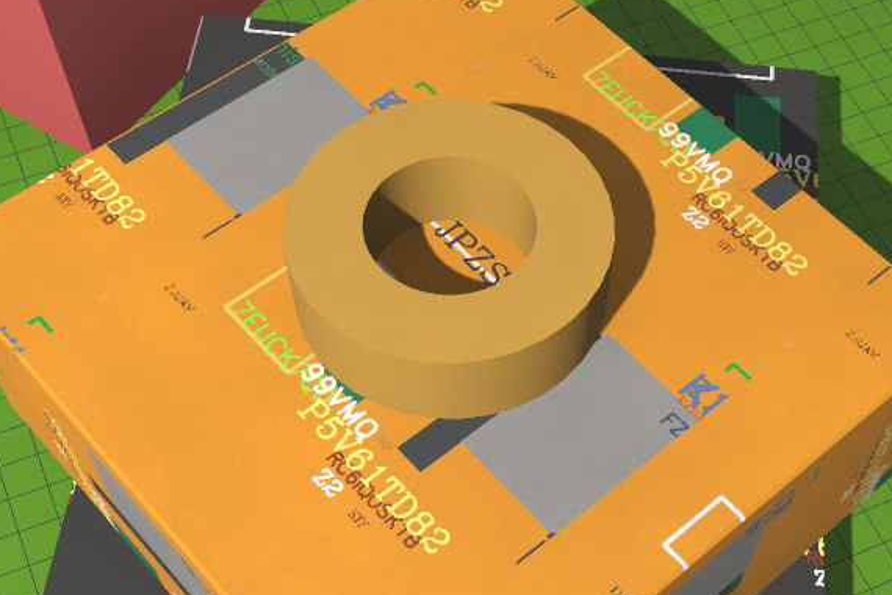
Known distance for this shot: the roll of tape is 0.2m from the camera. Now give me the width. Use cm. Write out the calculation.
Depth ~ 20.0 cm (from the question)
Opposite edges: (285, 258), (611, 258)
Span in the image = 611 - 285 = 326 px
Focal length ~ 1440 px
Physical span = depth * span in the image / focal length = 20.0 * 326 / 1440 = 4.5 cm
